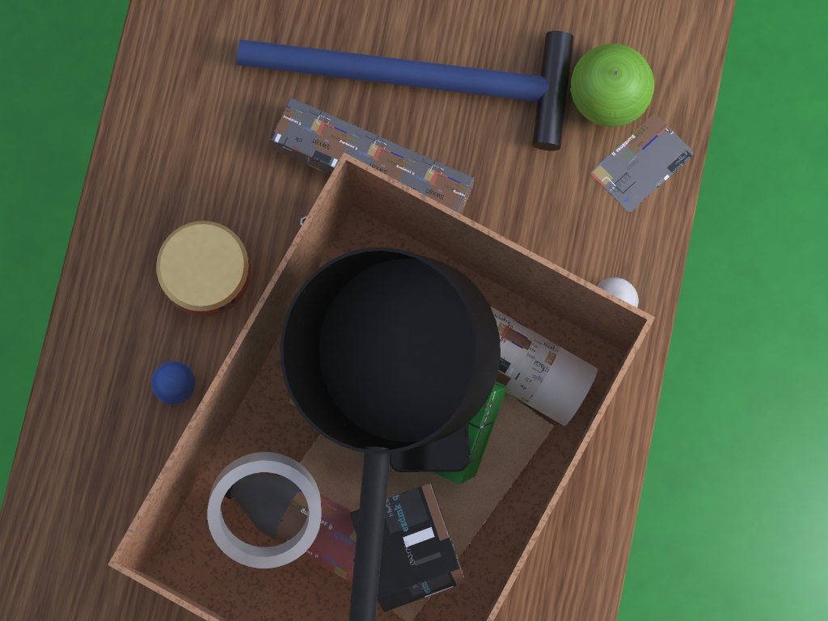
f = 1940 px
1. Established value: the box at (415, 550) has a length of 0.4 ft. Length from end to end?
0.4 ft
